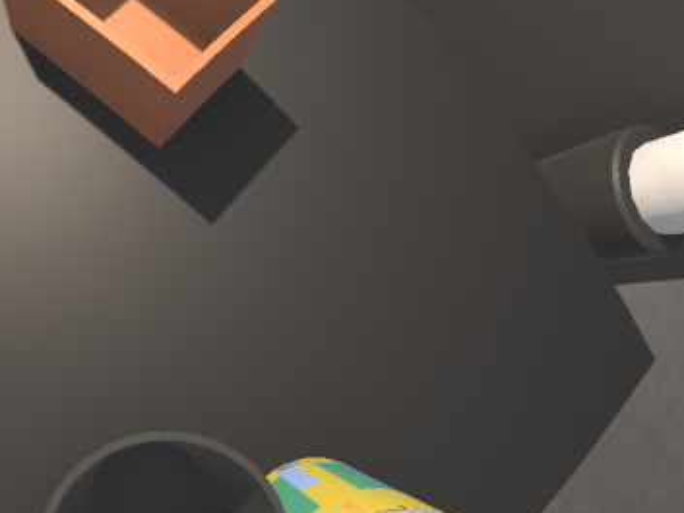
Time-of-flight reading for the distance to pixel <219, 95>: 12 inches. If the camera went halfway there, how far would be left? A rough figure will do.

6 inches

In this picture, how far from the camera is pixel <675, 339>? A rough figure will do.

roughly 58 inches

